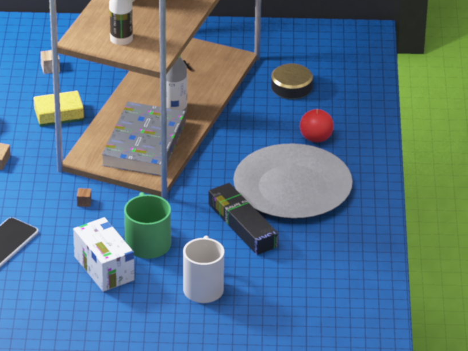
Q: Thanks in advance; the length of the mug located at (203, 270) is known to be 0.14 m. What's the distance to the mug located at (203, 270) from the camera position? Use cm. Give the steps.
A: Physical size ≈ 14.0 cm (given)
Edge pixels: (203, 237), (203, 302)
Size in the image = 302 - 237 = 65 px
Focal length ≈ 2340 px
Distance from the camera = focal length · physical size / size in the image = 2340 · 14.0 / 65 = 504.0 cm
